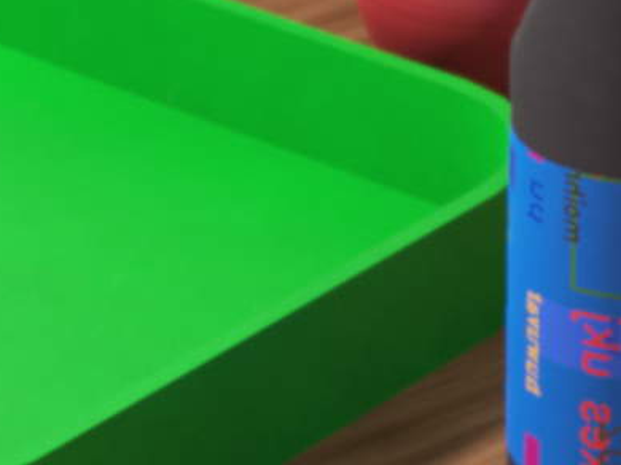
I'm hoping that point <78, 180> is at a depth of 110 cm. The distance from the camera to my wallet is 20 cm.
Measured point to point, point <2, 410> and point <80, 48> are 15 cm apart.
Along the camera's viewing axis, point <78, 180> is 89 cm out.
